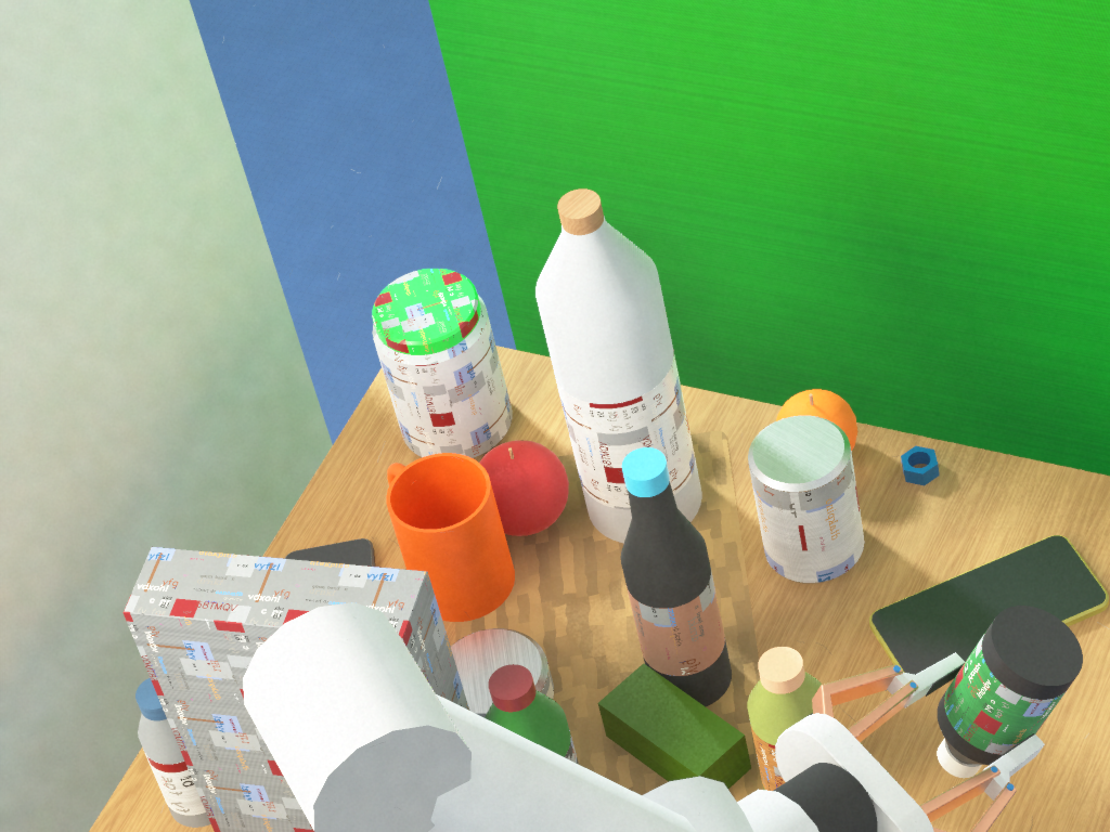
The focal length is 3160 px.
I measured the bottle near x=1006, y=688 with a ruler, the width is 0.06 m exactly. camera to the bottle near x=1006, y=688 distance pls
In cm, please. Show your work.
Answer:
Real span ≈ 6.0 cm (your figure)
Opposite edges: (963, 666), (1042, 723)
Apparent span = √((1042 - 963)² + (723 - 666)²) = 97 px
Distance = focal length · real span / apparent span = 3160 · 6.0 / 97 = 195.5 cm
